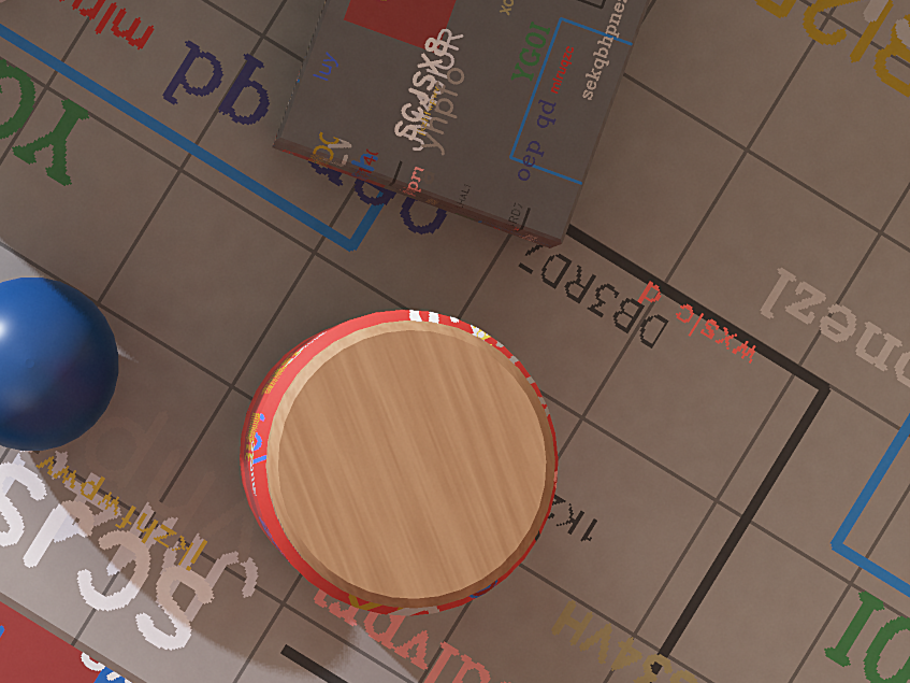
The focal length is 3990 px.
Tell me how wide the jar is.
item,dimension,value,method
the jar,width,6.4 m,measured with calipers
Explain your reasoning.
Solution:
6.4 m can't be right, so I'll go by the picture.
Distance from the camera ≈ 80.5 cm
Opposite edges: (265, 531), (540, 393)
Size in pixels = √((540 − 265)² + (531 − 393)²) = 308 px
Actual size = distance from the camera × size in pixels ÷ focal length = 80.5 × 308 ÷ 3990 = 6.2 cm
